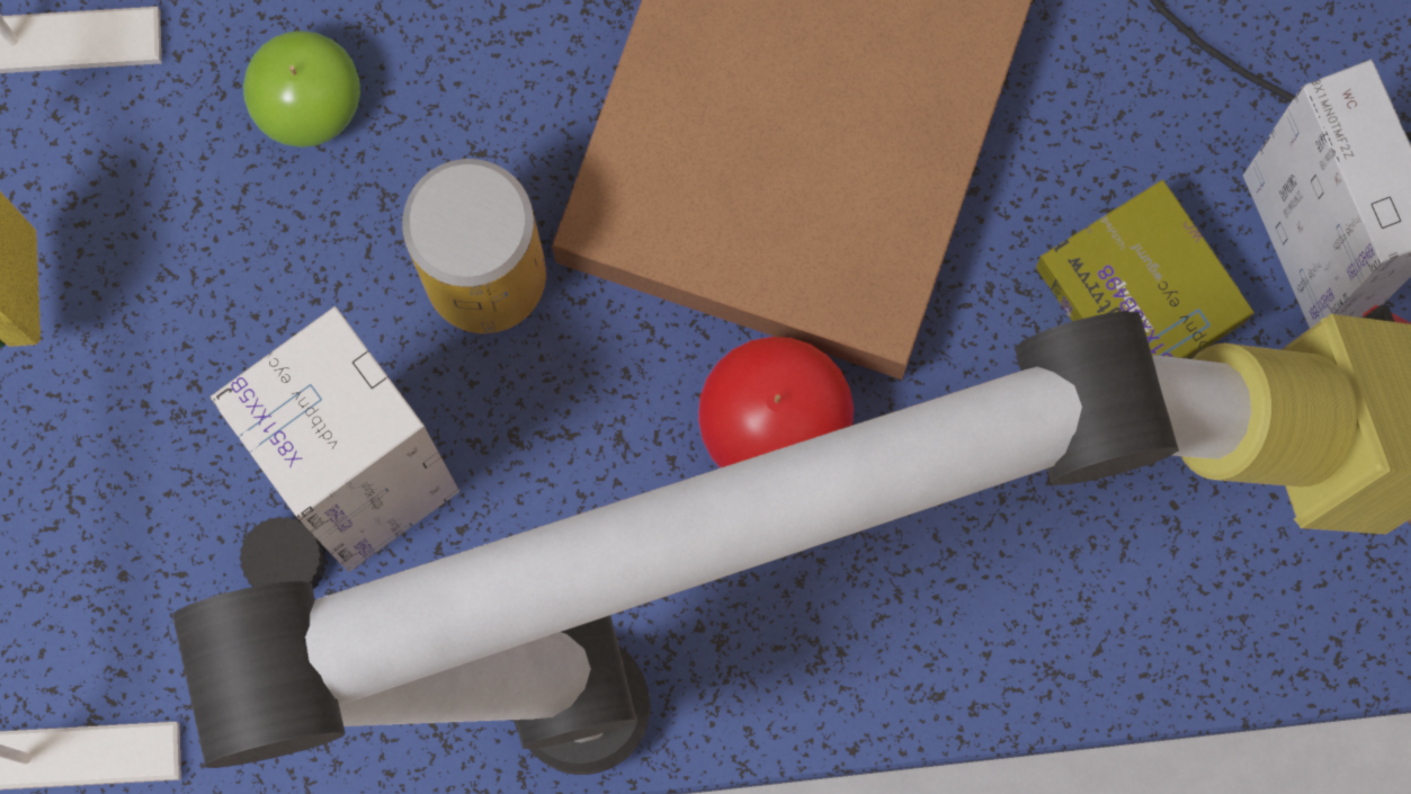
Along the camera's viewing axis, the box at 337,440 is 1.4m out.
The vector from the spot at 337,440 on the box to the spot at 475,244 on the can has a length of 0.15m.
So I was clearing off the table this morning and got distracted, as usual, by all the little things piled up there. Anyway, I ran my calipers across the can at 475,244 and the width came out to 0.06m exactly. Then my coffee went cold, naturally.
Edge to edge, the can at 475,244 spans 0.06m.
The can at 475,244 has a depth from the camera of 1.42m.
